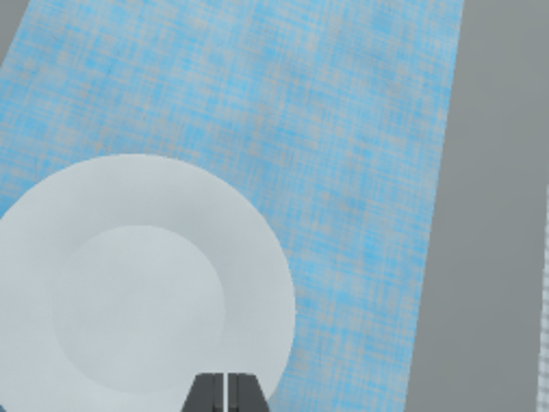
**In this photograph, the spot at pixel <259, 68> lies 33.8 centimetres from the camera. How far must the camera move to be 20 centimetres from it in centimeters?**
13.8 centimetres

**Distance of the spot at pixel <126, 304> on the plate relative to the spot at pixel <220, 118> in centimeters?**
11.9 centimetres

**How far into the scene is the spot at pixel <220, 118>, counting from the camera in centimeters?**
31.9 centimetres

